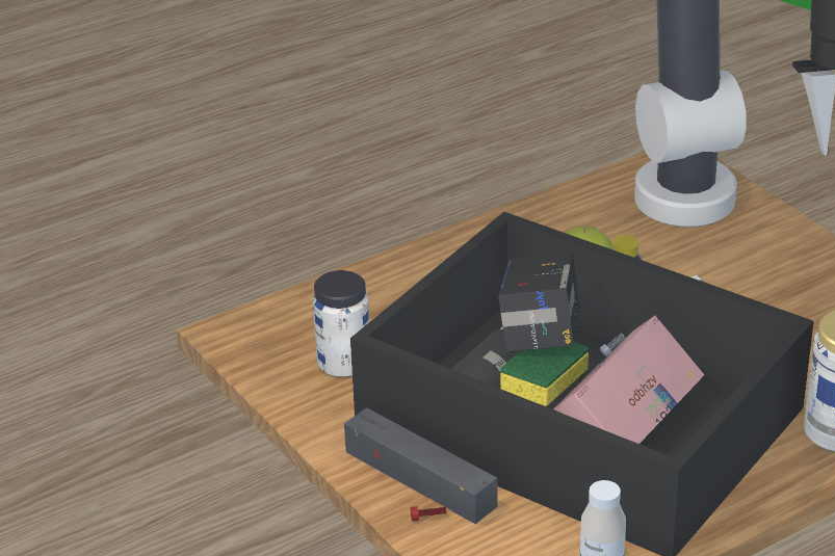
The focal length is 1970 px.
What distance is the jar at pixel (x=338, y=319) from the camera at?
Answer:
7.2 feet, roughly.
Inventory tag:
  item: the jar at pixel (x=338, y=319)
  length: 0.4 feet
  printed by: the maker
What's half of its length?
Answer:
That would be 0.2 feet.
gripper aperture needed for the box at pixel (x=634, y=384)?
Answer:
0.3 feet wide.
